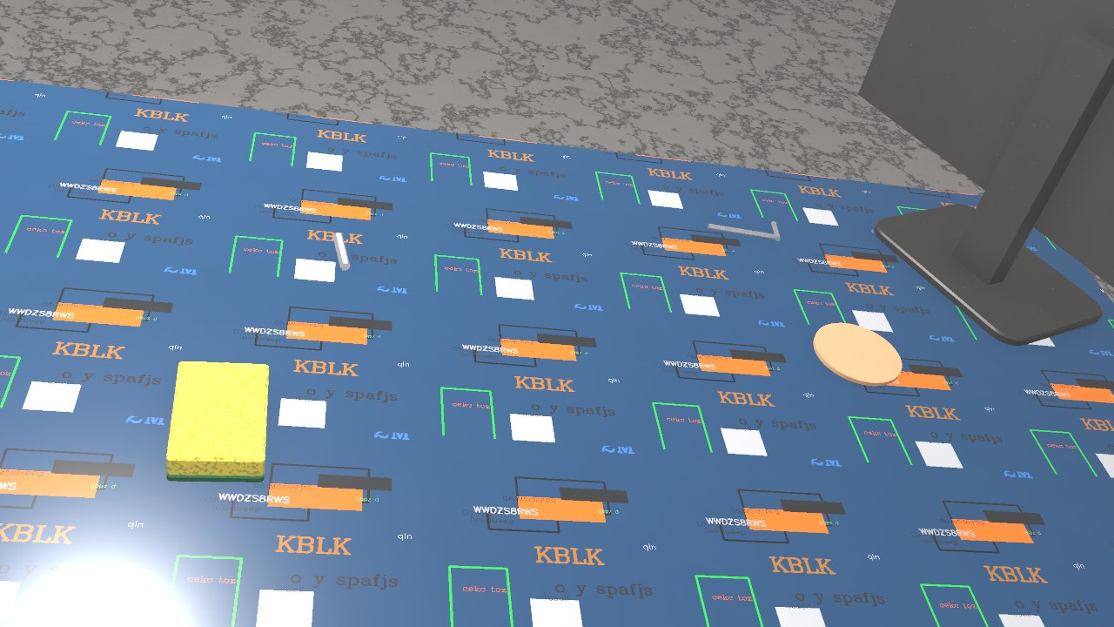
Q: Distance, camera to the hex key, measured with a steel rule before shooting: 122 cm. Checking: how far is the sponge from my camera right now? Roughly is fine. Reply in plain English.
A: Depth: 83 cm.
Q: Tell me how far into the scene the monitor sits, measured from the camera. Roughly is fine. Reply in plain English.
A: That's 116 cm.
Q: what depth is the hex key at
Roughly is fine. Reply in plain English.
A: It's 122 cm, as stated.
